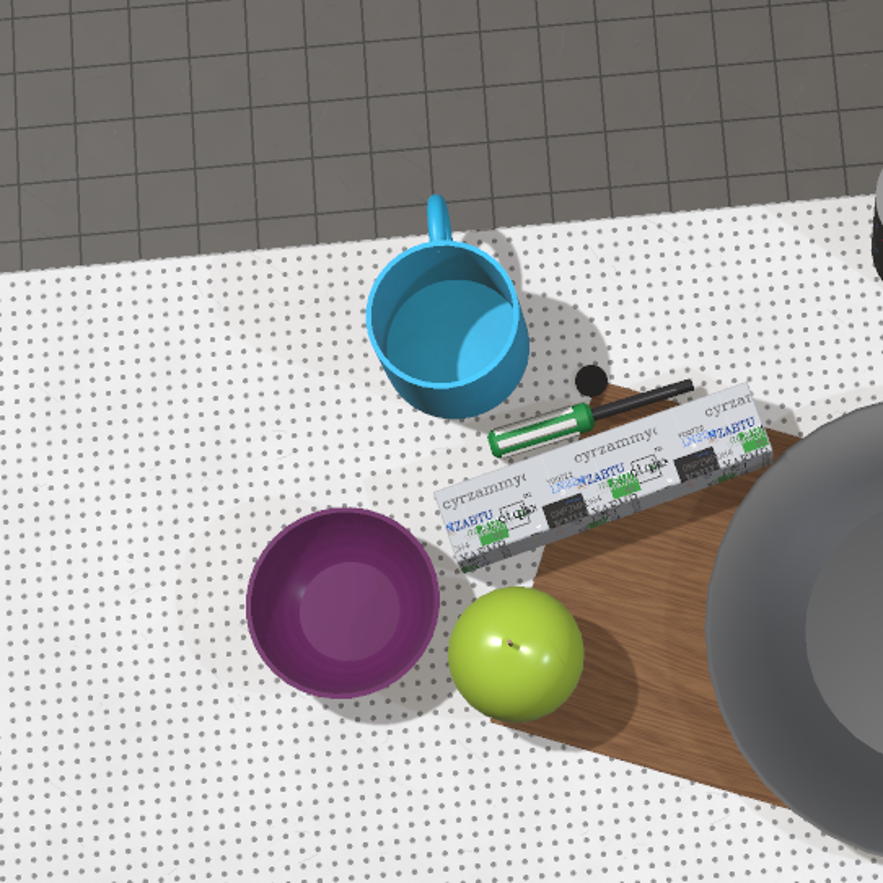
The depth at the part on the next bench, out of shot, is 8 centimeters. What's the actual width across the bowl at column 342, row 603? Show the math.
Distance from the camera ≈ 181.6 cm
Edge pixels: (246, 602), (439, 602)
Size in the image = 439 − 246 = 193 px
Focal length ≈ 3230 px
Real size = distance from the camera × size in the image ÷ focal length = 181.6 × 193 ÷ 3230 = 10.9 cm
